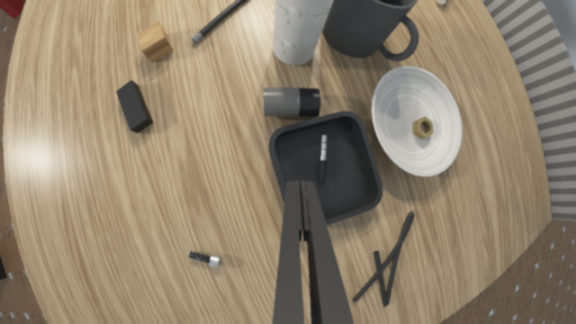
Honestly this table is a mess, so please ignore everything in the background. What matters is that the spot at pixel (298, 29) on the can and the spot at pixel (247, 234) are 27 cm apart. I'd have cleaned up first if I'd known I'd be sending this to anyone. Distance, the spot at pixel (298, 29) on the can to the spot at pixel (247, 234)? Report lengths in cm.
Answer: Taking depth into account, the spot at pixel (298, 29) on the can and the spot at pixel (247, 234) are 27 cm apart.
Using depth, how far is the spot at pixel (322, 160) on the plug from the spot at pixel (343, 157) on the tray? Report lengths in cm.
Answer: The direct distance between the spot at pixel (322, 160) on the plug and the spot at pixel (343, 157) on the tray works out to 3.5 cm.
